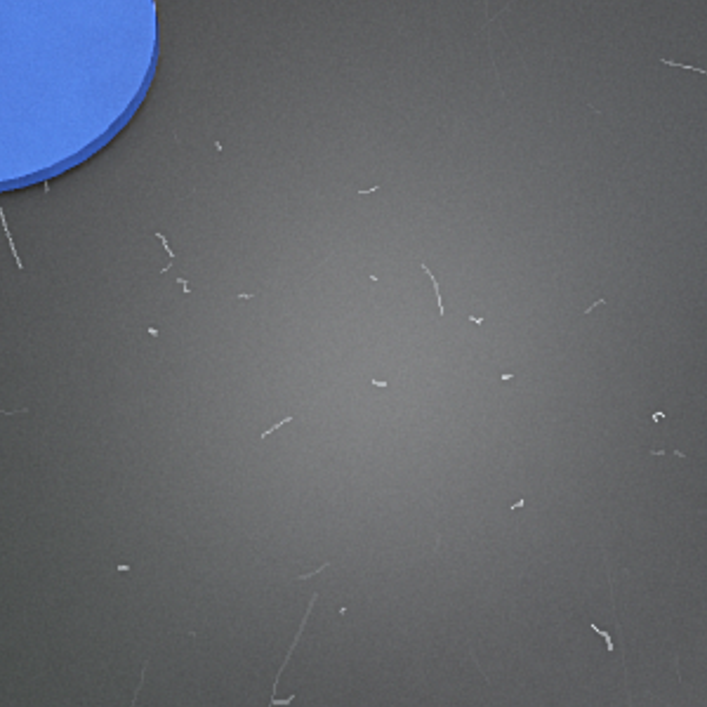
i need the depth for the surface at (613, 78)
24 cm
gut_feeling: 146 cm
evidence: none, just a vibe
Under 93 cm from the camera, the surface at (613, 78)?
Yes
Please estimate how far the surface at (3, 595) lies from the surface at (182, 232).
9.5 cm
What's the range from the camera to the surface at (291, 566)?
19.5 cm
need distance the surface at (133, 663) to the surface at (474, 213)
13.5 cm
